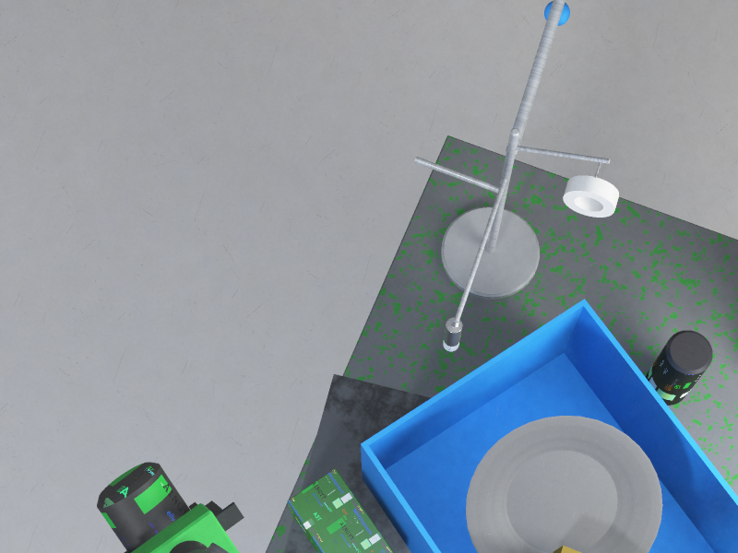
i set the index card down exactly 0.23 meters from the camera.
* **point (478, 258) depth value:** 1.4 meters
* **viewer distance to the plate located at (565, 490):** 1.4 meters
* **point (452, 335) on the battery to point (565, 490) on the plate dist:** 0.2 meters
